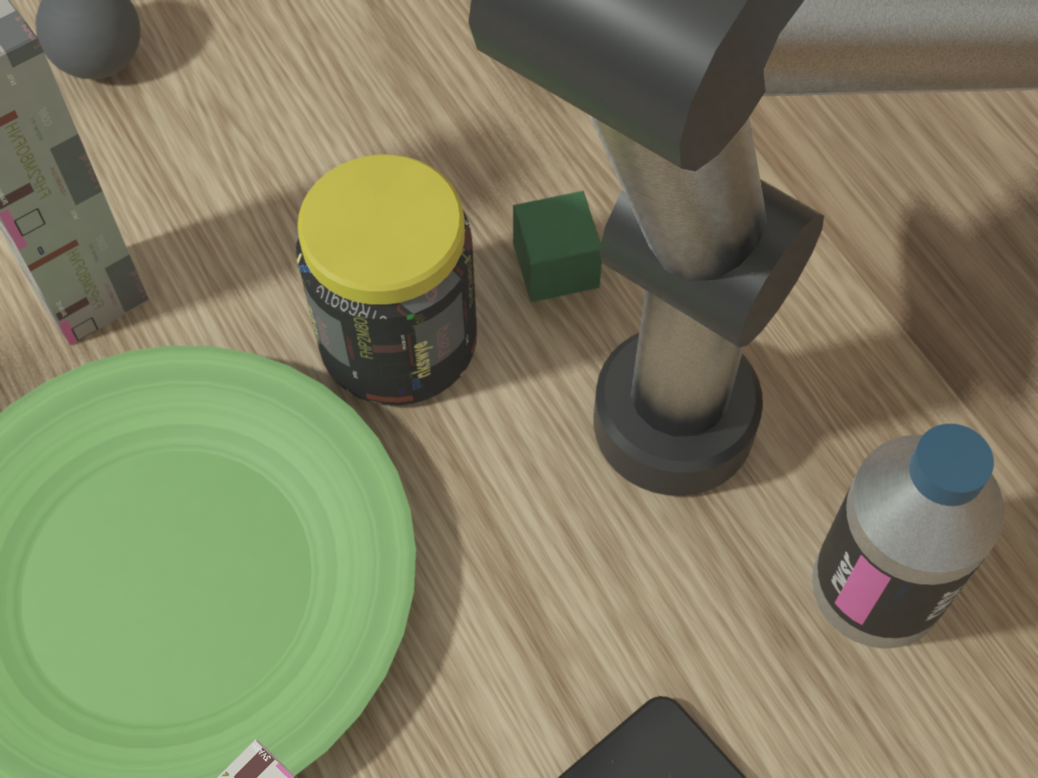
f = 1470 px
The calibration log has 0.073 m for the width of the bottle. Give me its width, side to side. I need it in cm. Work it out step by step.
True span = 7.3 cm (as stated)
Answer: 7.3 cm
